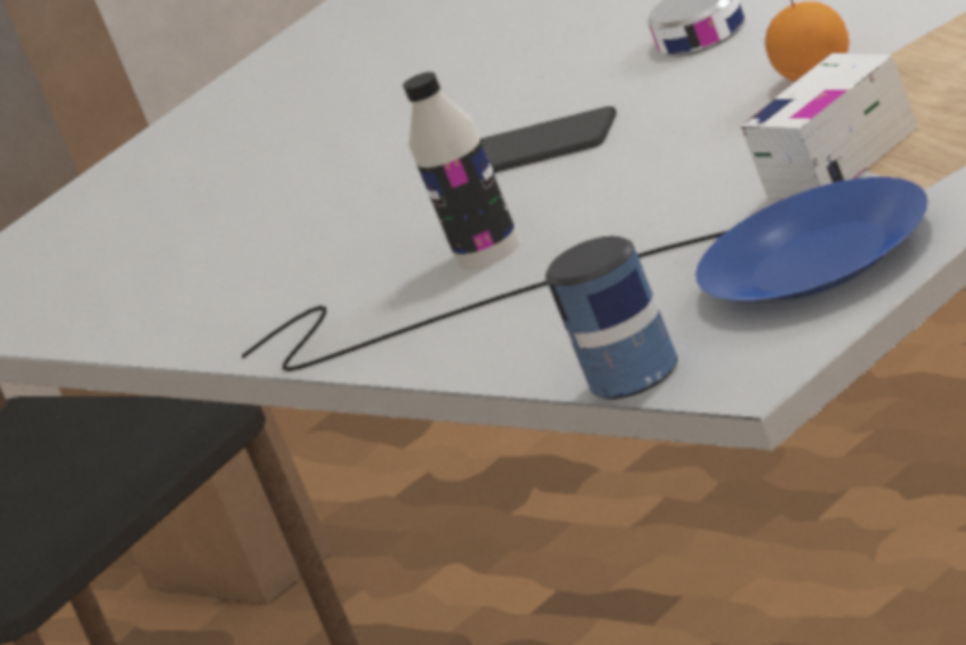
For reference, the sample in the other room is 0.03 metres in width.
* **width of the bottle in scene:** 0.05 metres
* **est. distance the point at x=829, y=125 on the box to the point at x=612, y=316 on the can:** 0.34 metres
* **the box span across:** 0.14 metres
